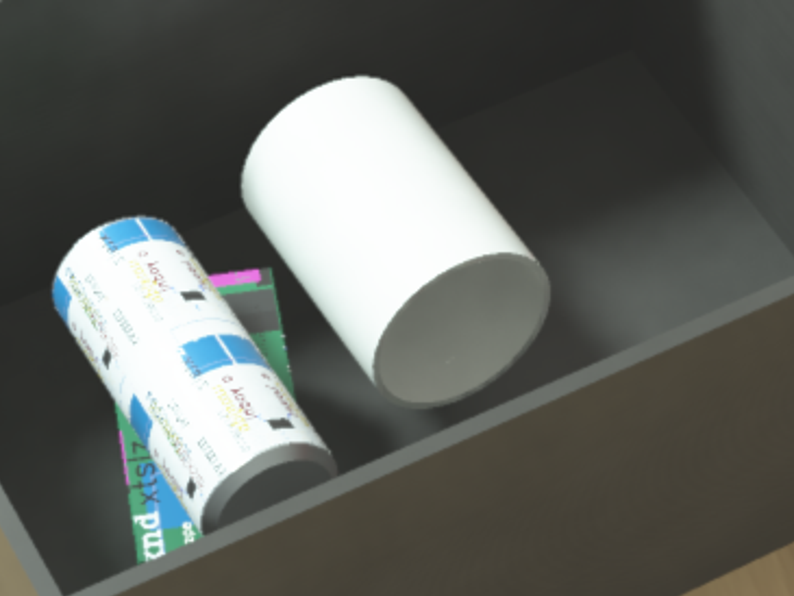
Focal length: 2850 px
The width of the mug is 7.4 centimetres.
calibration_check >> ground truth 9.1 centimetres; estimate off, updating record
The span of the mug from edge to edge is 9.1 centimetres.
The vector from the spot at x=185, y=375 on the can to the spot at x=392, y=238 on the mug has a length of 13.2 centimetres.
